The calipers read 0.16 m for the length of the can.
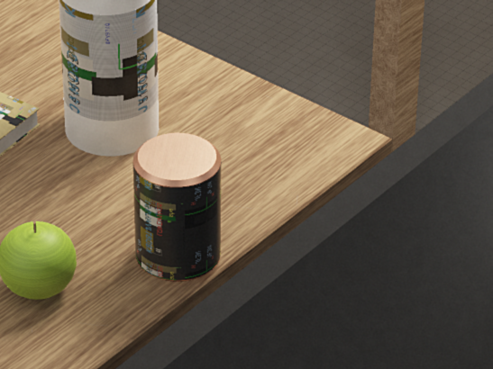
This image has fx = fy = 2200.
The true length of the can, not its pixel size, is 0.16 m.
